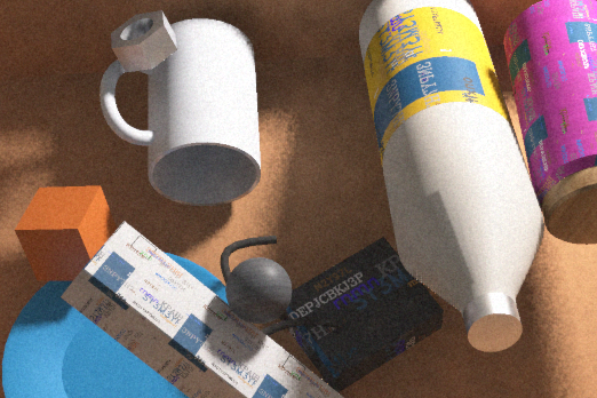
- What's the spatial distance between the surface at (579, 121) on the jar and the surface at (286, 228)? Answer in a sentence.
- From the surface at (579, 121) on the jar to the surface at (286, 228) it is 23.5 cm.
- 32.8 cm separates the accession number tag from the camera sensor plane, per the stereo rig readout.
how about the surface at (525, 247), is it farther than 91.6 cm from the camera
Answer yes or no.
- no
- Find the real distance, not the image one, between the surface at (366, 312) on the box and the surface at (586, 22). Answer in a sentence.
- Going straight from the surface at (366, 312) on the box to the surface at (586, 22) covers 23.1 cm.
